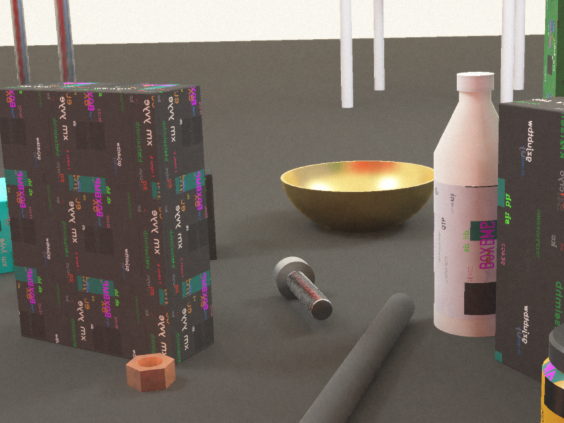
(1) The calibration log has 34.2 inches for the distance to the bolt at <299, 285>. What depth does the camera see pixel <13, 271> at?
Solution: 40.8 inches from the camera.
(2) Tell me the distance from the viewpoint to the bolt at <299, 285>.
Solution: It's 34.2 inches away.
